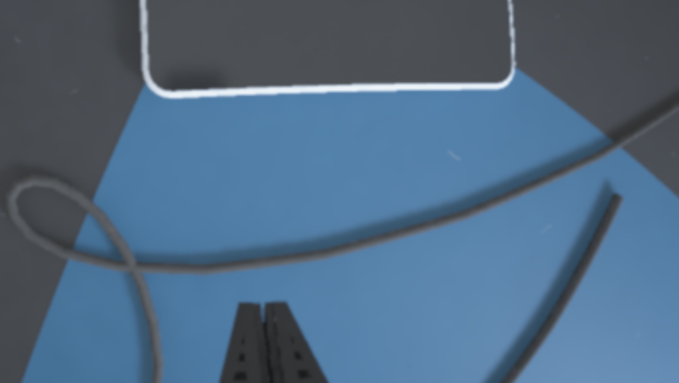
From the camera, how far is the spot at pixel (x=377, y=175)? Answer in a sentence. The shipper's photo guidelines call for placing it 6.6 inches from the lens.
I'd say 8.4 inches.

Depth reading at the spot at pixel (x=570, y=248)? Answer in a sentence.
I'd estimate 10 inches.

